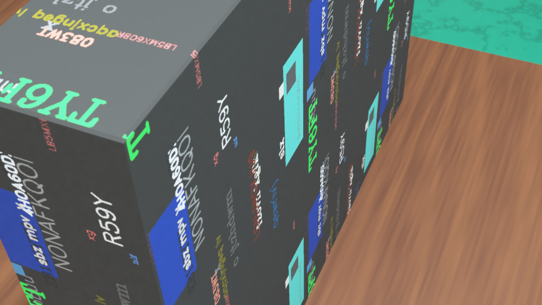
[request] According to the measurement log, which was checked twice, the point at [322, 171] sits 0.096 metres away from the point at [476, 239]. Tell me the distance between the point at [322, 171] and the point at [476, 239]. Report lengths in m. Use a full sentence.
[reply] The Euclidean distance from the point at [322, 171] to the point at [476, 239] measures 0.096 metres.
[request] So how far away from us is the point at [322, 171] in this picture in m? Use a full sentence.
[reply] The range from the camera to the point at [322, 171] is 0.281 metres.
